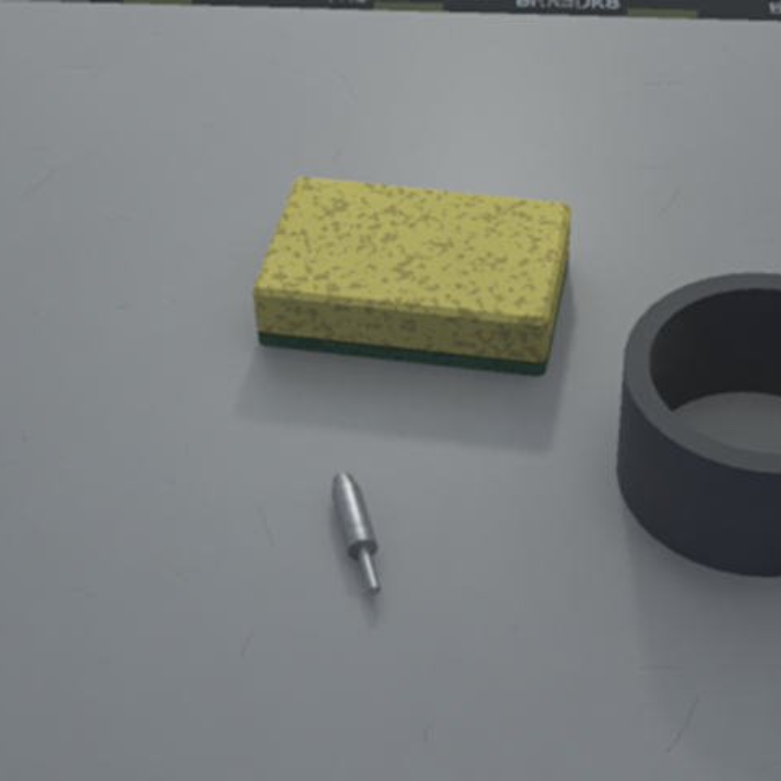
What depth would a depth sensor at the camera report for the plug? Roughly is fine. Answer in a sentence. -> I'd estimate 59 cm.
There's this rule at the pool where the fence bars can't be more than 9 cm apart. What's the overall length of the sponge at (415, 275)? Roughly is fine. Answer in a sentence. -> It measures roughly 11 cm.
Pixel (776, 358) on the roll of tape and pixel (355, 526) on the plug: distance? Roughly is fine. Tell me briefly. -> Looks like 16 cm.
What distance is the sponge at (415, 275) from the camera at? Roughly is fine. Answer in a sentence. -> The sponge at (415, 275) sits about 65 cm away.
